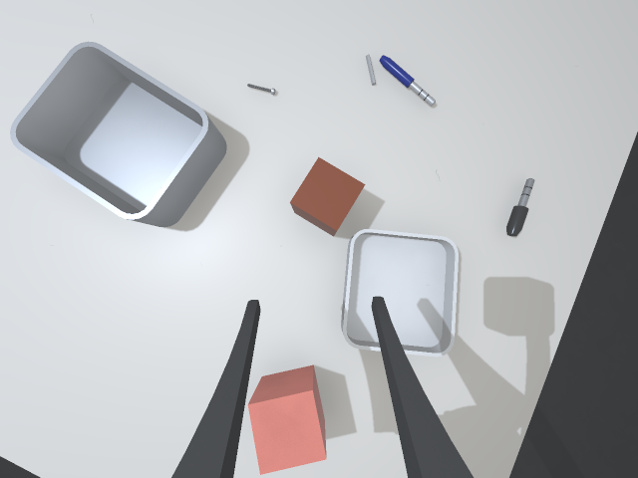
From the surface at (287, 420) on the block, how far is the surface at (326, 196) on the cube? 166 millimetres
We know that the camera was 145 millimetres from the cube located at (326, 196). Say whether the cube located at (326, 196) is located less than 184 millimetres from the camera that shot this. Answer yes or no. yes
